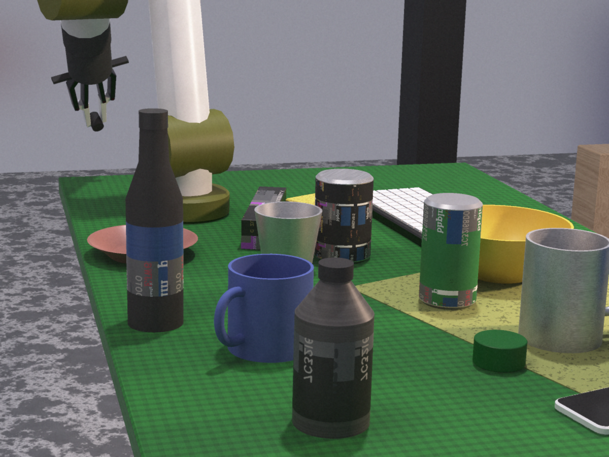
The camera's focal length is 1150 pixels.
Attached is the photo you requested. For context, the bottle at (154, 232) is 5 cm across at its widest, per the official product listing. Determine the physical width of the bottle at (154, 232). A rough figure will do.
5 cm

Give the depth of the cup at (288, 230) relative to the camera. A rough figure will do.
117 cm

